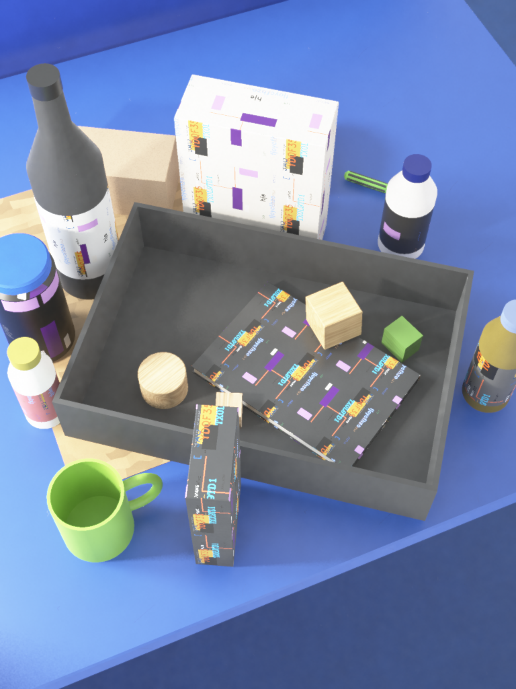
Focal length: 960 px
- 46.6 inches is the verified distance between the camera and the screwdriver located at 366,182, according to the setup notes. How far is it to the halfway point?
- 23.3 inches
